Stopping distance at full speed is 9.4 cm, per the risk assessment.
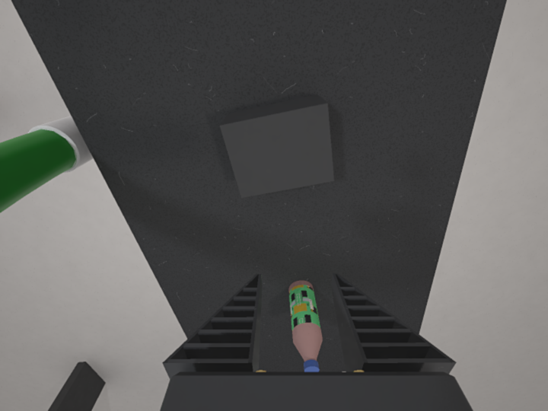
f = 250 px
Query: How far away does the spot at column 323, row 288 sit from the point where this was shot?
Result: roughly 69.3 cm
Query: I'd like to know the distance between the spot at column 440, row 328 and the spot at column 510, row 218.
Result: roughly 106.7 cm
